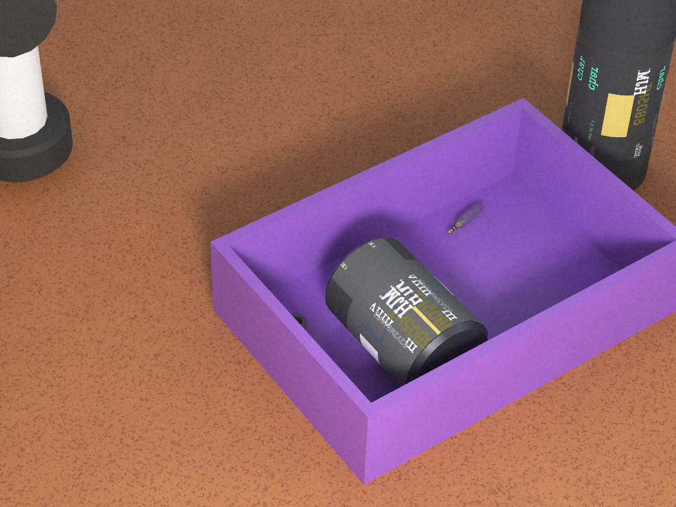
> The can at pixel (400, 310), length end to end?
11.2 centimetres
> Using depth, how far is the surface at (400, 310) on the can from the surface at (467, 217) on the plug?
18.2 centimetres
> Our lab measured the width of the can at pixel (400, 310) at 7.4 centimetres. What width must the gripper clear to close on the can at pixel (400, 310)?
7.4 centimetres
